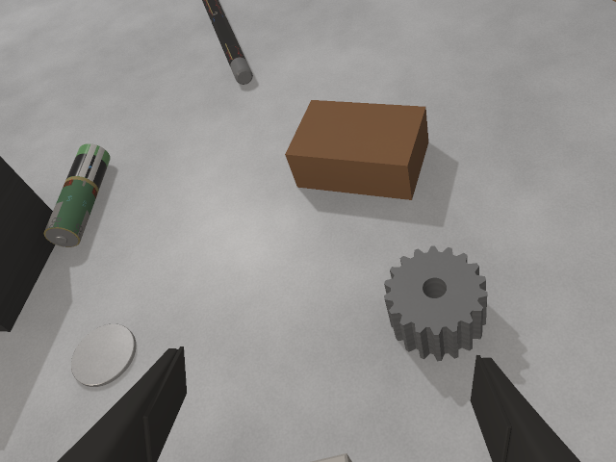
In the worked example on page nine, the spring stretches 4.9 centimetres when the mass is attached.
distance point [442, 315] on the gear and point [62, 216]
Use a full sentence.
The Euclidean distance from point [442, 315] on the gear to point [62, 216] measures 16.5 centimetres.

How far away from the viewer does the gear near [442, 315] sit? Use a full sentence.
Along the camera's viewing axis, the gear near [442, 315] is 16.4 centimetres out.

